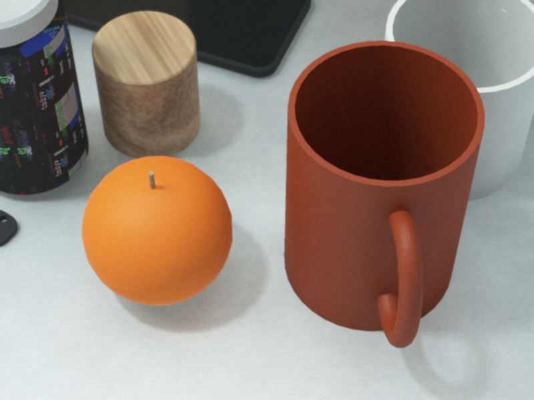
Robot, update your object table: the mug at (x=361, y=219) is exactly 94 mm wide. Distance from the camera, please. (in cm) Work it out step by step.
Physical size = 9.4 cm (from the question)
Edges: (286, 170), (465, 209)
Size in pixels = sqrt((465 - 286)**2 + (209 - 170)**2) = 183 px
Focal length ~ 1190 px
Depth = focal length * physical size / size in pixels = 1190 * 9.4 / 183 = 61.1 cm
